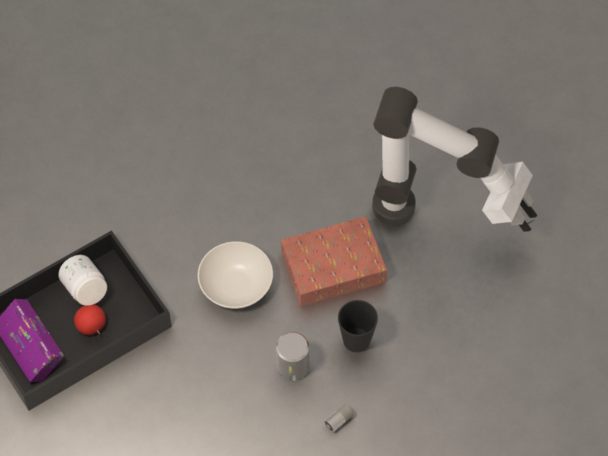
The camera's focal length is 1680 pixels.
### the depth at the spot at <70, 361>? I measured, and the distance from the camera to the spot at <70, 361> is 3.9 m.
3.9 m

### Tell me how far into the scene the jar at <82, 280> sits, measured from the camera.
3.86 m

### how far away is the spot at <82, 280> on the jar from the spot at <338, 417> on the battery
0.67 m

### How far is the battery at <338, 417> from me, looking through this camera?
3.79 m

